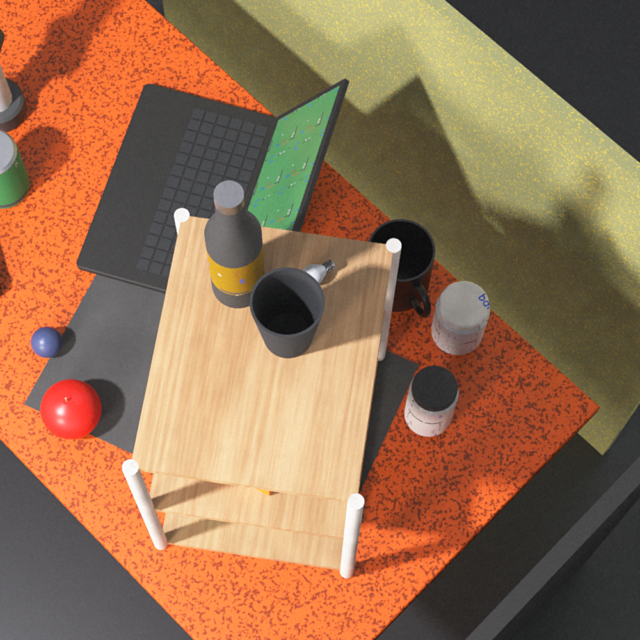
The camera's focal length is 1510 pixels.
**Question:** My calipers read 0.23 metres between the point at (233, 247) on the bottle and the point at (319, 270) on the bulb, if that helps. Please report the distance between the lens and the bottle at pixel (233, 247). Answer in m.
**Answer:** 2.15 metres

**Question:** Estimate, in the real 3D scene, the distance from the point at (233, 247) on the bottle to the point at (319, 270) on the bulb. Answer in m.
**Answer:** 0.23 metres

